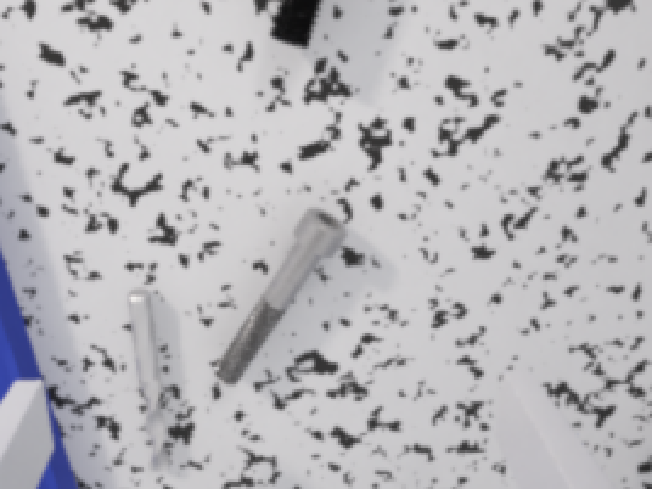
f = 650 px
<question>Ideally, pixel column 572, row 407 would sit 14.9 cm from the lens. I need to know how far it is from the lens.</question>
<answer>20.7 cm, roughly.</answer>
